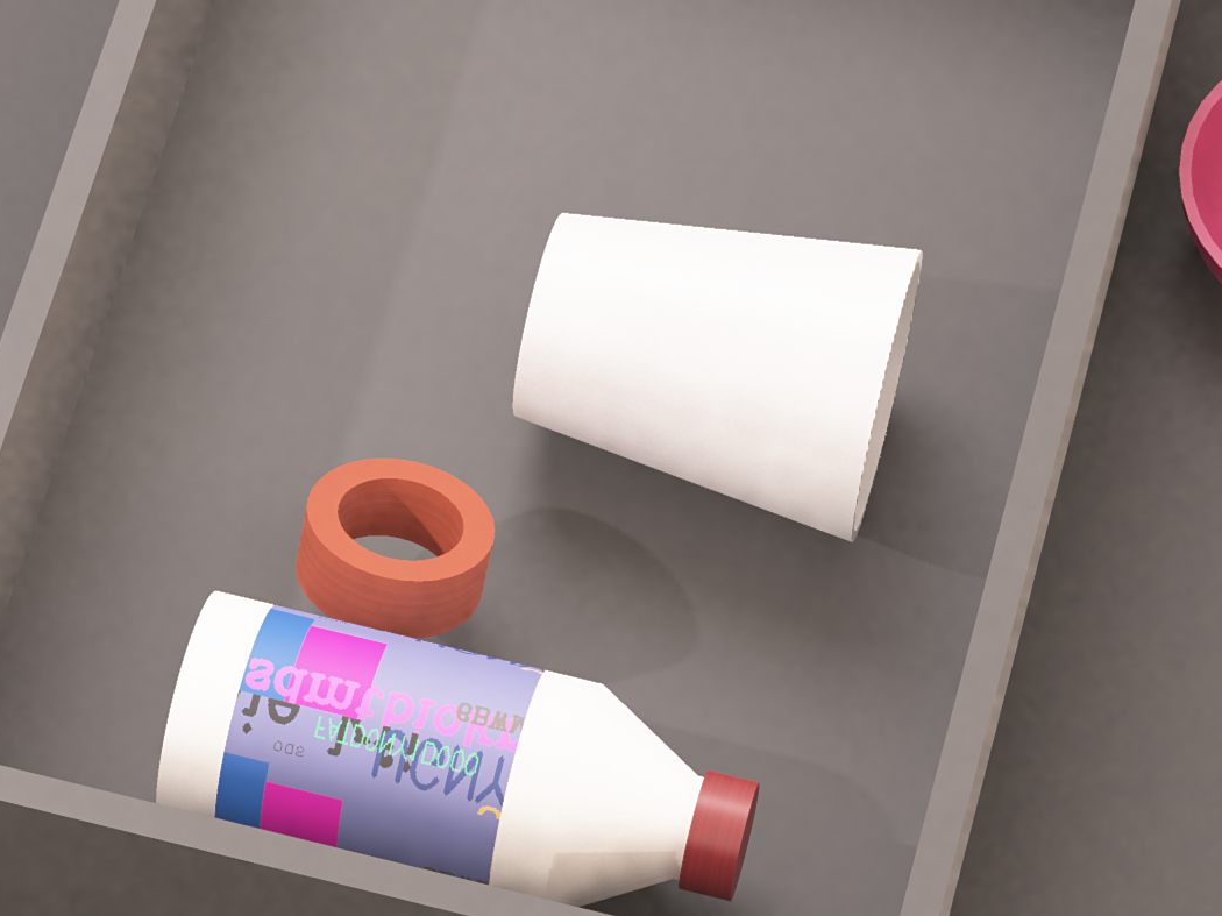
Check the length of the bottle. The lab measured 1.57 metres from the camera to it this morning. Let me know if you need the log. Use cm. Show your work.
Depth = 157.0 cm, as given
Edge pixels: (175, 693), (749, 834)
Span in the image = √((749 - 175)² + (834 - 693)²) = 591 px
Focal length ≈ 6580 px
Actual span = depth × span in the image / focal length = 157.0 × 591 / 6580 = 14.1 cm
